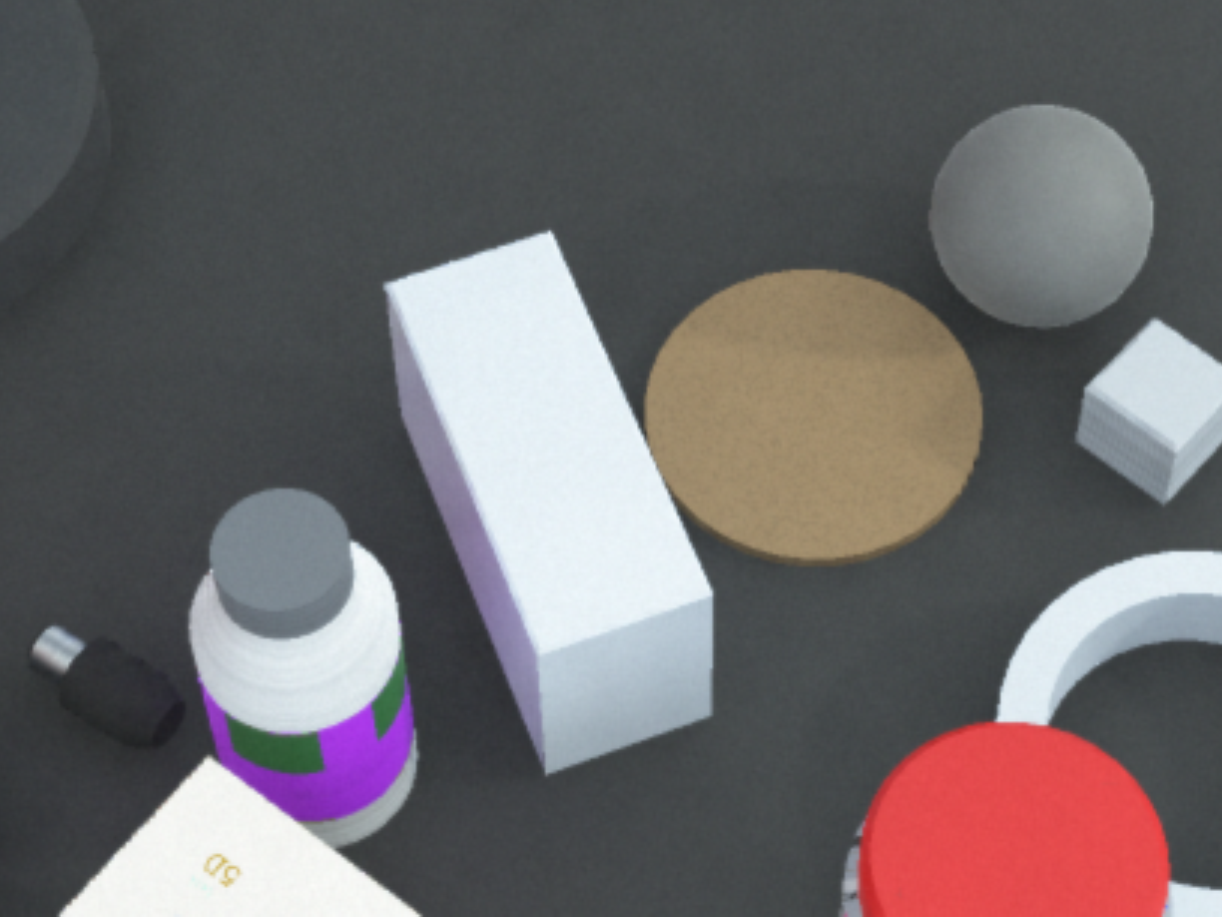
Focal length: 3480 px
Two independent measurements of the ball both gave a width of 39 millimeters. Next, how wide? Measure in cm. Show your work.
True span = 3.9 cm (from the question)
So the width is 3.9 cm.
